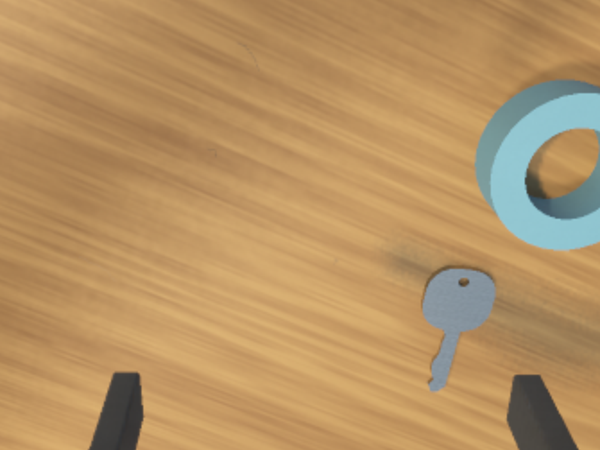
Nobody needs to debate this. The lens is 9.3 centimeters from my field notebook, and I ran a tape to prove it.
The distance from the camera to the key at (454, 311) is 29 centimeters.
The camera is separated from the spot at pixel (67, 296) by 28 centimeters.
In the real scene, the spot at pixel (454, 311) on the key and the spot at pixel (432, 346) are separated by 2 centimeters, point to point.
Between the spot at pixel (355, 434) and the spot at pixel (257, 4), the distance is 18 centimeters.
